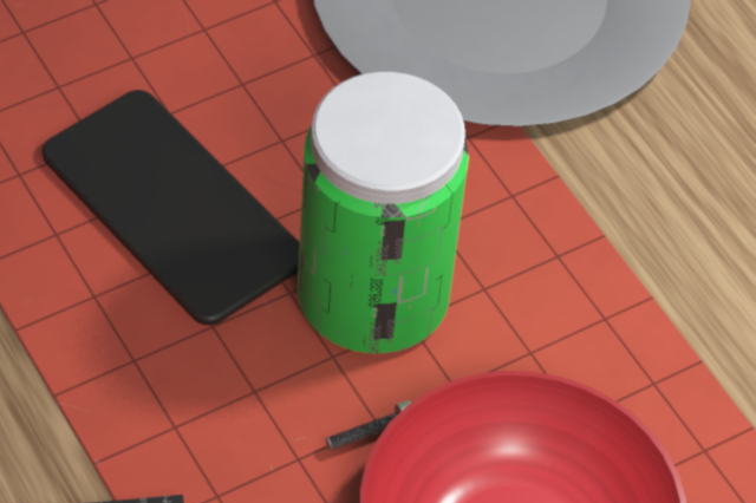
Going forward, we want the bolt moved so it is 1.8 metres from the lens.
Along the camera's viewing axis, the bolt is 1.3 metres out.
